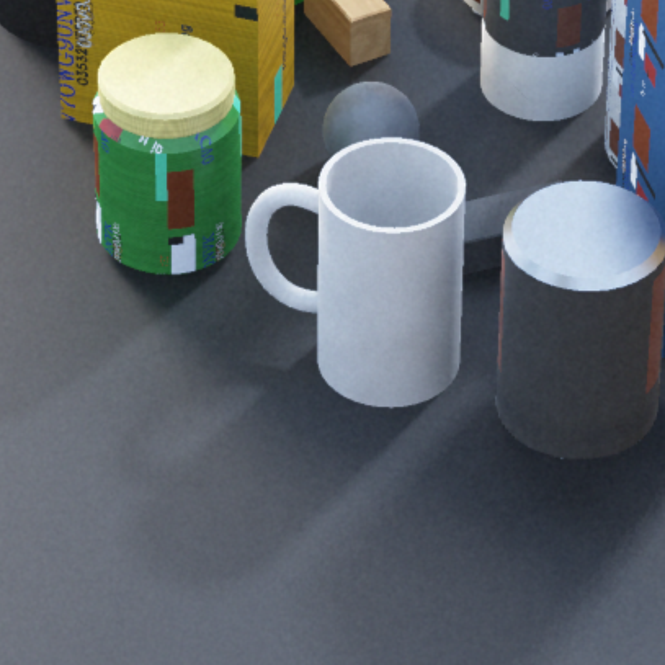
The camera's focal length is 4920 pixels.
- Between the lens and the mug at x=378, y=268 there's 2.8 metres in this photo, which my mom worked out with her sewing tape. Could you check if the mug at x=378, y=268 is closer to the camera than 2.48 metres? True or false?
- false
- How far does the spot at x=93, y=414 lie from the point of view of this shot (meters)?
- approximately 2.86 metres
